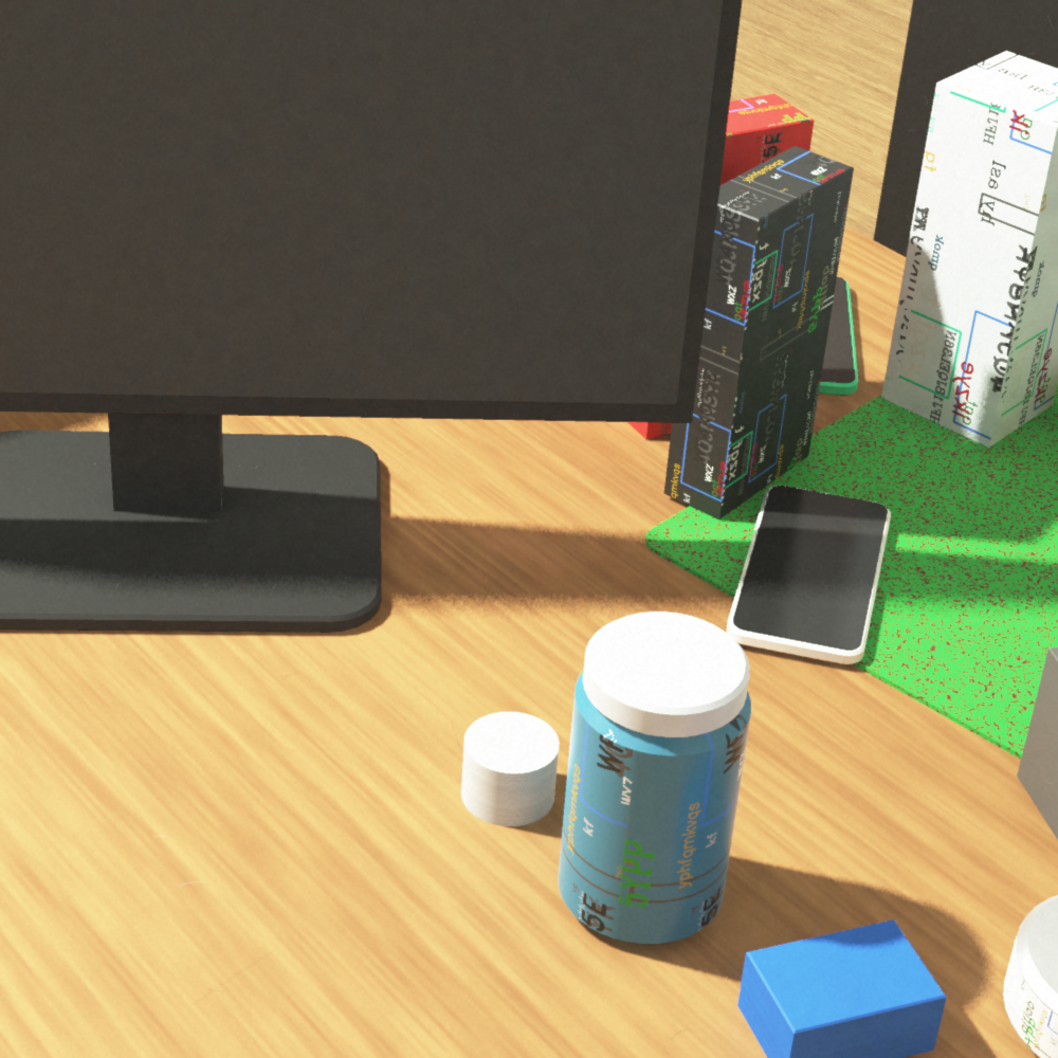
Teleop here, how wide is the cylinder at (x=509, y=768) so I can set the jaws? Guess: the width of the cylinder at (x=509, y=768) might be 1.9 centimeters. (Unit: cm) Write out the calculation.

Depth ≈ 93.6 cm
Opposite edges: (463, 766), (555, 771)
Apparent size = √((555 - 463)² + (771 - 766)²) = 92 px
Focal length ≈ 2150 px
Actual size = depth · apparent size / focal length = 93.6 · 92 / 2150 = 4.0 cm
